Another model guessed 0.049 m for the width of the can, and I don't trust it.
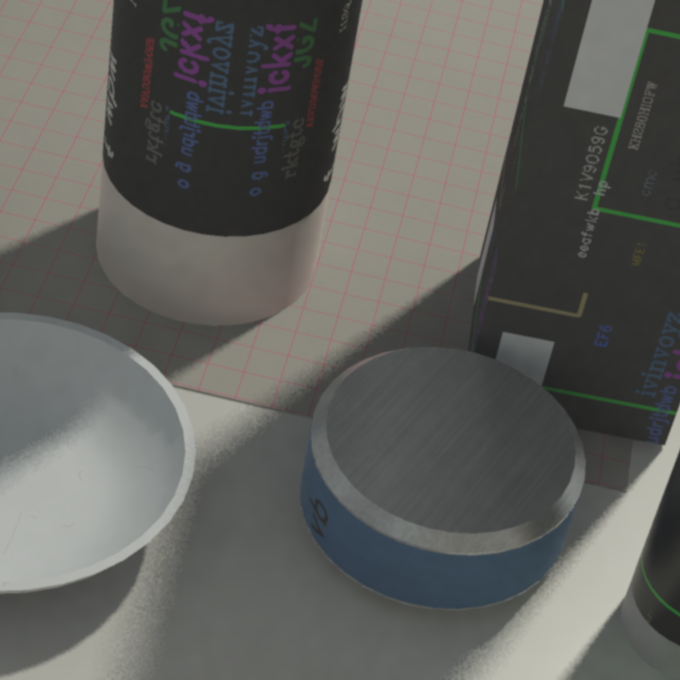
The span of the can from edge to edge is 0.082 m.
